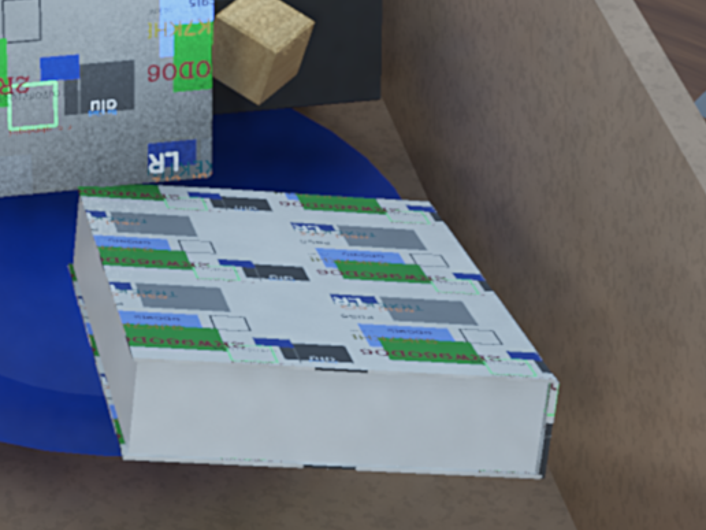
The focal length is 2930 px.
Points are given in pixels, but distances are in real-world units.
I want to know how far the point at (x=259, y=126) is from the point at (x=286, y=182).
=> About 3.2 centimetres
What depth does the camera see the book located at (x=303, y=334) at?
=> About 81.8 centimetres
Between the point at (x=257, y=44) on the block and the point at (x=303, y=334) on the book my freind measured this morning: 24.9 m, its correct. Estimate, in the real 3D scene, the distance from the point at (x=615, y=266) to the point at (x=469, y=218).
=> About 15.2 centimetres
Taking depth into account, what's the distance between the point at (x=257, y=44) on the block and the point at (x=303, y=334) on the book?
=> Roughly 24.9 centimetres. The 24.9 m figure must have the wrong number or unit.
